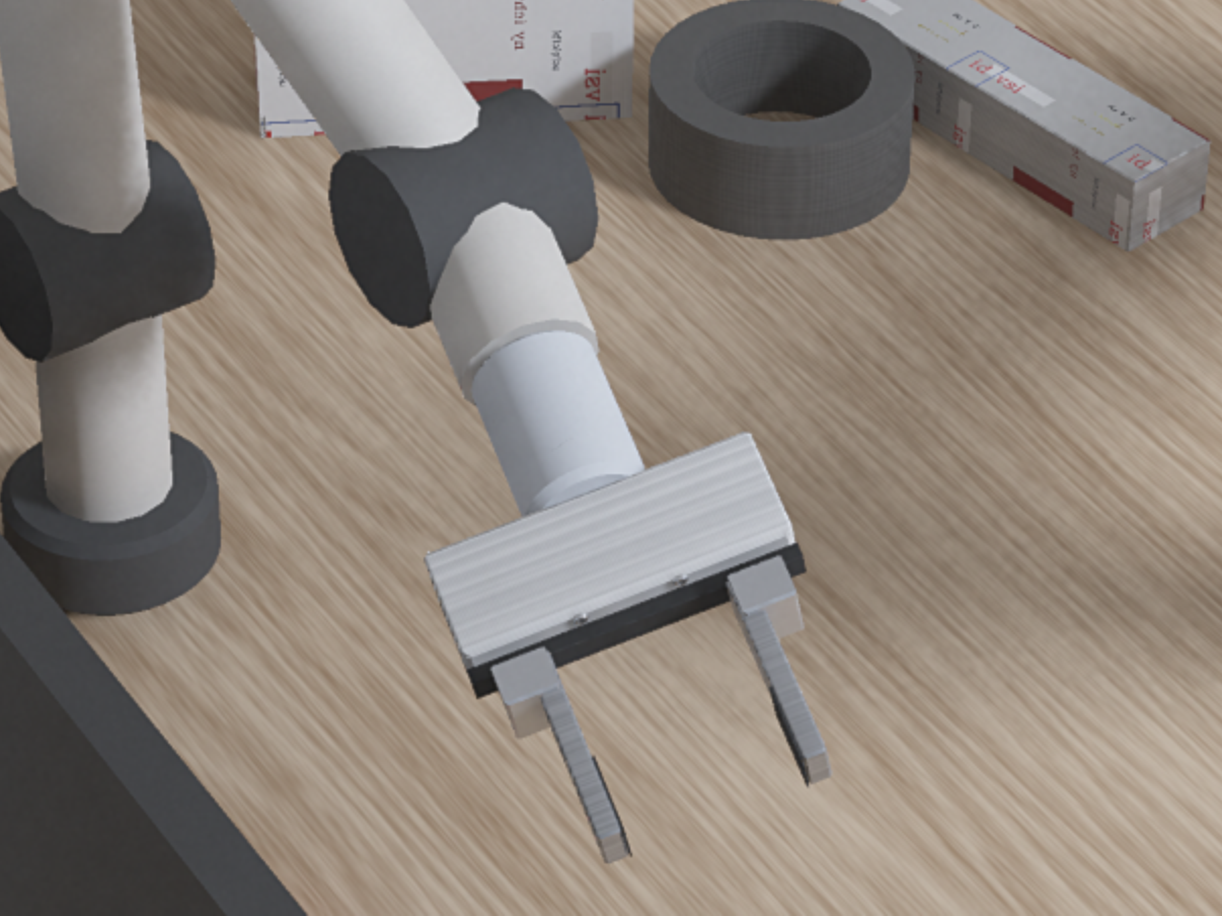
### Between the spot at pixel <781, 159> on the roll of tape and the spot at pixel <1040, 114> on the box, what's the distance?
12 cm.

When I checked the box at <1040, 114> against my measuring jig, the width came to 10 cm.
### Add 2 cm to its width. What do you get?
12 cm.

